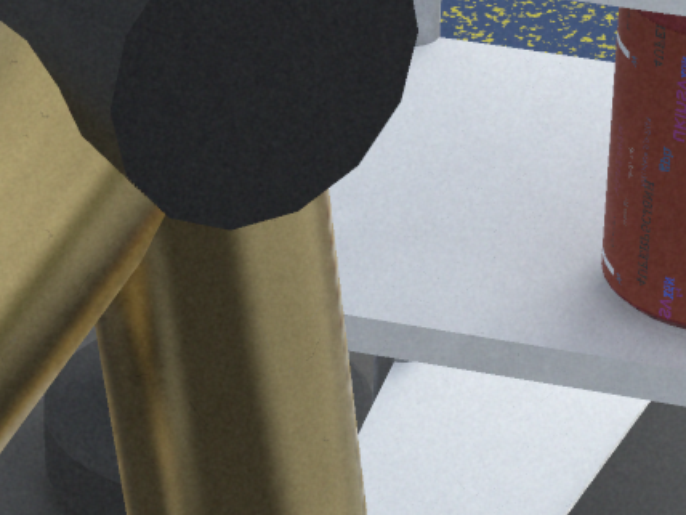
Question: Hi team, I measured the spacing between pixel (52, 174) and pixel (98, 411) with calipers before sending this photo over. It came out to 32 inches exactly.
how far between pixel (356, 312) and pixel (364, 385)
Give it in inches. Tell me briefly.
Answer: The segment joining pixel (356, 312) and pixel (364, 385) has a length of 16.3 inches.

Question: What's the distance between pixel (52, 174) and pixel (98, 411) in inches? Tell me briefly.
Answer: The distance from pixel (52, 174) to pixel (98, 411) is 32 inches.

